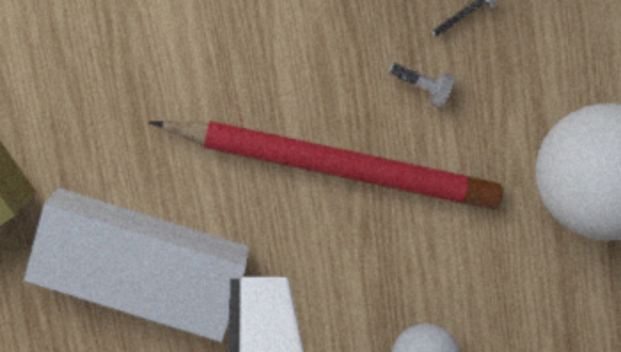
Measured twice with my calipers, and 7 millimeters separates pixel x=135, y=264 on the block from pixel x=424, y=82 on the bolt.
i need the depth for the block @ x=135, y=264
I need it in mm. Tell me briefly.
About 419 millimeters from the camera.
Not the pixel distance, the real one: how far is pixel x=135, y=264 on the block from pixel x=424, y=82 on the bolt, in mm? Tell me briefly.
About 138 millimeters, going by the photo. Is 7 millimeters a typo?
